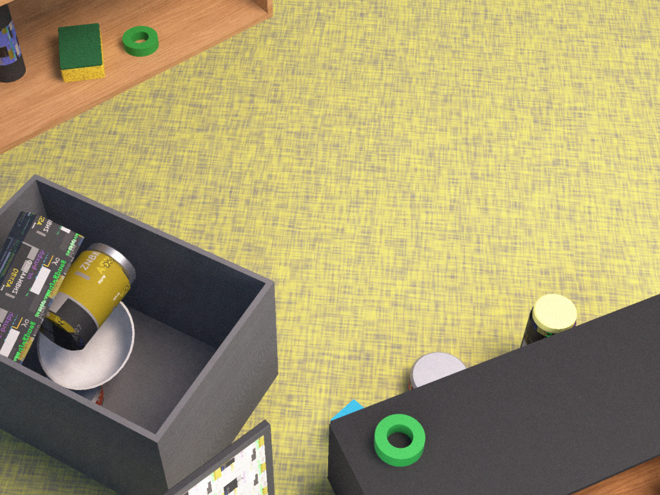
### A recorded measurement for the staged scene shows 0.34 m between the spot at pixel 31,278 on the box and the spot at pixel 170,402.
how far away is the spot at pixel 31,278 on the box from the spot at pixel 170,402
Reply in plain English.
It's 0.34 m.

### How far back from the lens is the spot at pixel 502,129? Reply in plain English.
Depth: 2.08 m.

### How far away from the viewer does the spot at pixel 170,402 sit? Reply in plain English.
That's 1.67 m.

